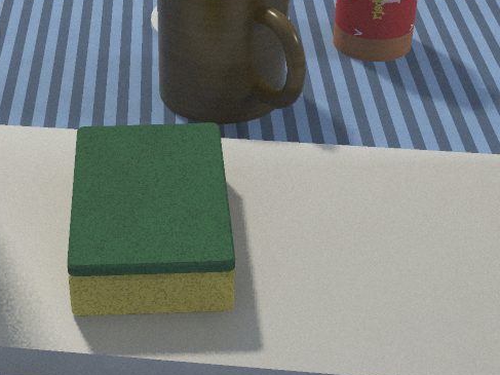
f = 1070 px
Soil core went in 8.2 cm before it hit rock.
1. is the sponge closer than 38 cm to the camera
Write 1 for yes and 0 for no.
0
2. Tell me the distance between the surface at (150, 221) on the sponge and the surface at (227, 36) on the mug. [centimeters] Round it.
Around 15 cm.
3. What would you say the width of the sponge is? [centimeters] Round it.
Around 7 cm.
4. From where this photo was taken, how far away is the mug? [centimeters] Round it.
Around 57 cm.
